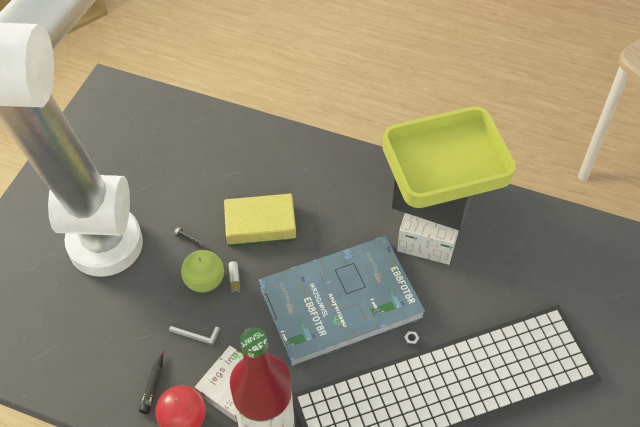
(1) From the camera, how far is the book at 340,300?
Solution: Around 1.36 meters
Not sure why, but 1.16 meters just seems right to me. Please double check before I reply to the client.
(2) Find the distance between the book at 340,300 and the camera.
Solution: Around 1.36 meters
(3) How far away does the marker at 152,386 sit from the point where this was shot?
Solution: Around 1.29 meters
